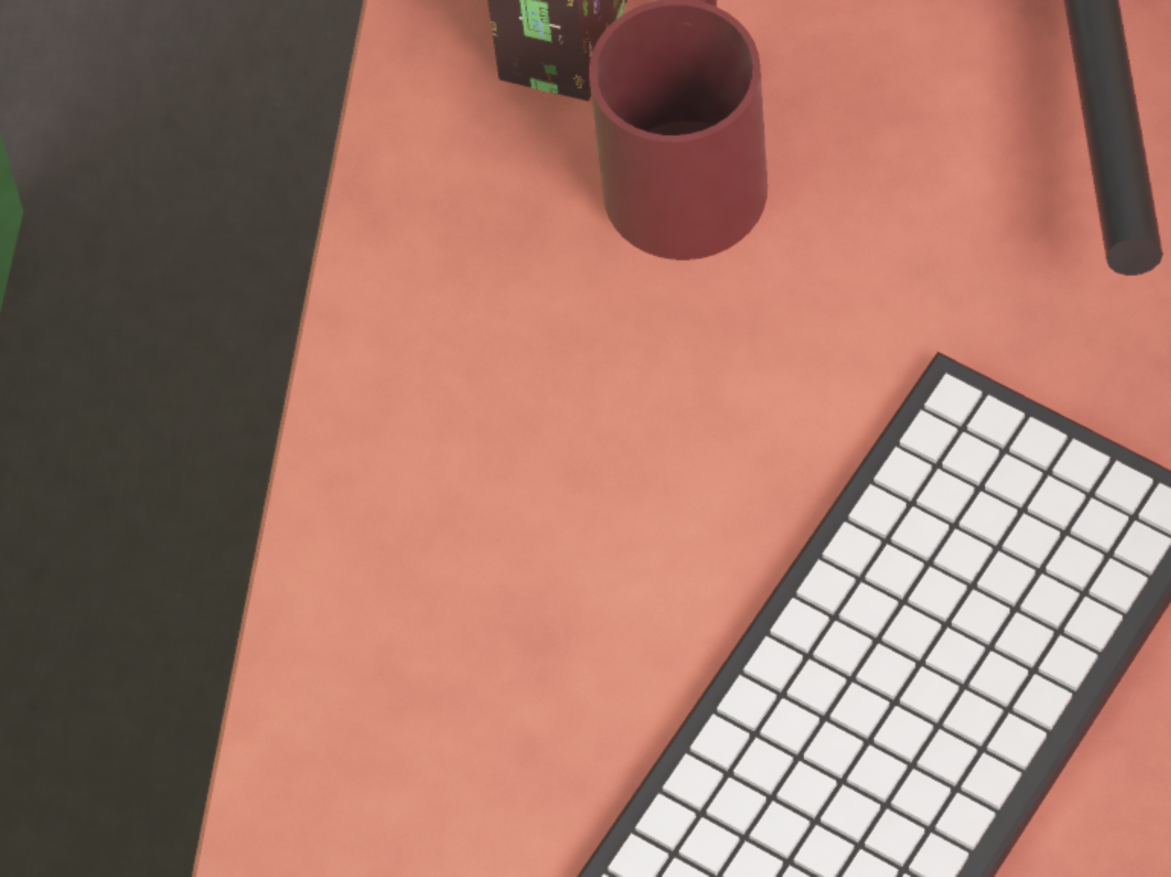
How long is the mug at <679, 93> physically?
10 cm or so.
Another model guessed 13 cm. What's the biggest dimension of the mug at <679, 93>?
Roughly 10 cm at its longest.
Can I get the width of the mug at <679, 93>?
Maybe 6 cm.
